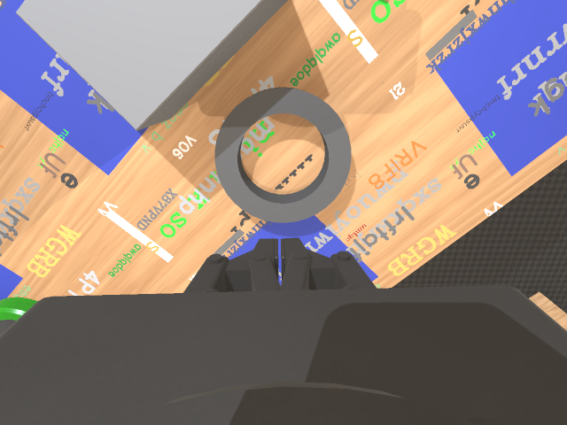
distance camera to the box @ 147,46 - 18.3 cm
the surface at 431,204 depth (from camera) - 30.3 cm
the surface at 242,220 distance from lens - 30.6 cm
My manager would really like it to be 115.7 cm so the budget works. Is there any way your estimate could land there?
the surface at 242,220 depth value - 30.6 cm
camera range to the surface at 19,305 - 32.7 cm
